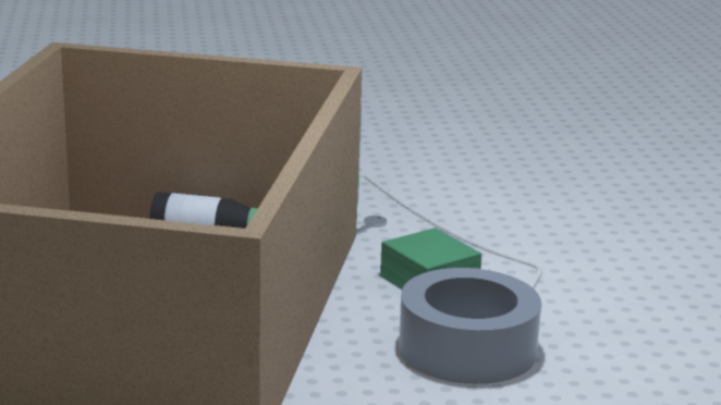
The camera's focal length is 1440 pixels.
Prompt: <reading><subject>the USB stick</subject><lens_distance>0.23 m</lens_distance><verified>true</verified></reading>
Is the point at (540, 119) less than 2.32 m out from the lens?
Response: Yes.

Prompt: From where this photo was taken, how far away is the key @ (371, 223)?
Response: 1.41 m.

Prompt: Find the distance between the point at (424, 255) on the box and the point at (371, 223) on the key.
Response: 0.15 m.

